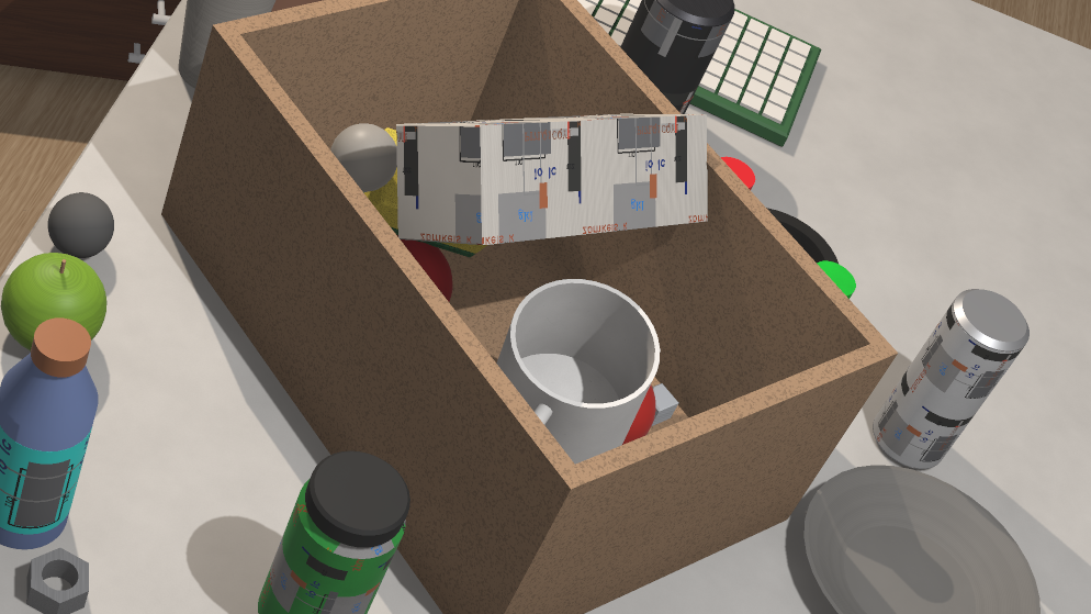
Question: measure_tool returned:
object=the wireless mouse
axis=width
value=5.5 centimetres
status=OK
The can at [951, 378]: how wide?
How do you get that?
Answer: Depth ≈ 137.3 cm
Edges: (917, 356), (983, 401)
Size in pixels = √((983 − 917)² + (401 − 356)²) = 80 px
Focal length ≈ 2080 px
Physical size = depth × size in pixels / focal length = 137.3 × 80 / 2080 = 5.3 cm
